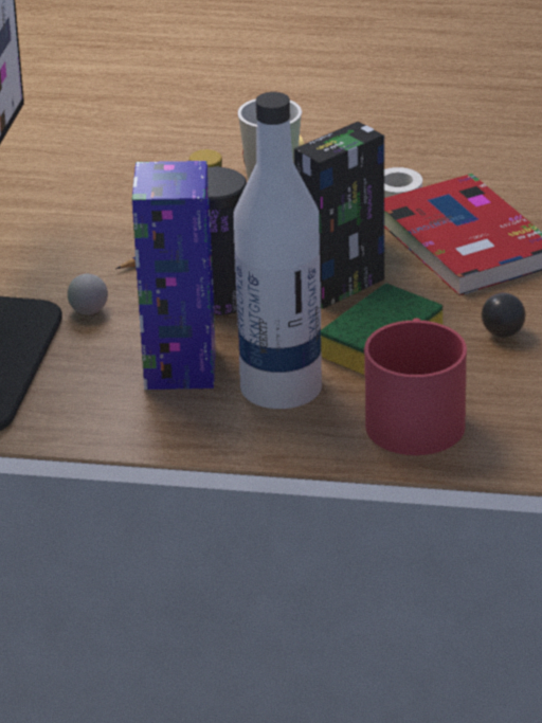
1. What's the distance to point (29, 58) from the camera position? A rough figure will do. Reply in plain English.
Point (29, 58) sits about 10 ft away.
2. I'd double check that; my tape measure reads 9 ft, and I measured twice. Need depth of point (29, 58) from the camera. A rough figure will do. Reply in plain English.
The stated value is 9 ft.
